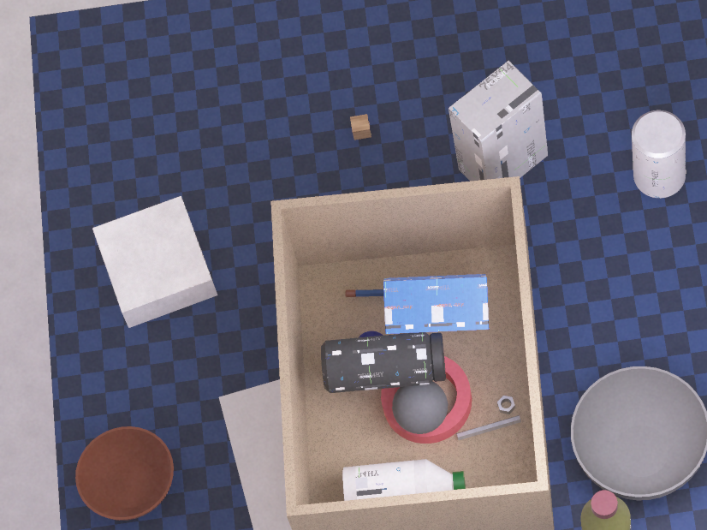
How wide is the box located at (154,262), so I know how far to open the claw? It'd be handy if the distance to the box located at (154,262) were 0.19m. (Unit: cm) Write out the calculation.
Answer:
Depth ≈ 357.7 cm
Endpoints: (110, 278), (198, 245)
Span in the image = √((198 - 110)² + (278 - 245)²) = 94 px
Focal length ≈ 2890 px
Physical span = depth · span in the image / focal length = 357.7 · 94 / 2890 = 11.6 cm
